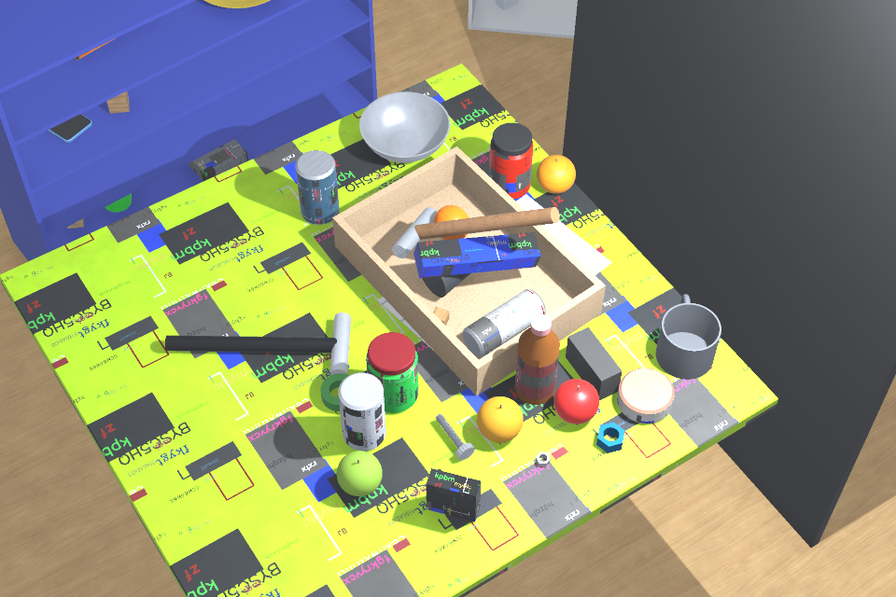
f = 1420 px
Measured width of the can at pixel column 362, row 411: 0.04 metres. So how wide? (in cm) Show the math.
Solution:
Physical span ≈ 4.0 cm (from the question)
There's nothing to calculate: the width is 4.0 cm.
